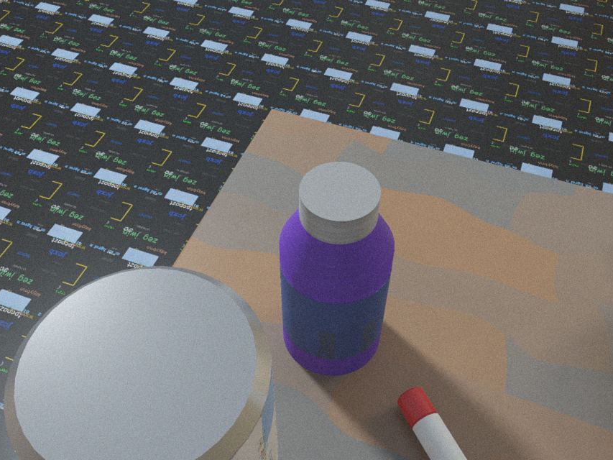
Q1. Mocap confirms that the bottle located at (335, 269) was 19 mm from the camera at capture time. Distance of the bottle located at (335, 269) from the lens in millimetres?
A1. 19 mm can't be right. It looks like about 249 mm.

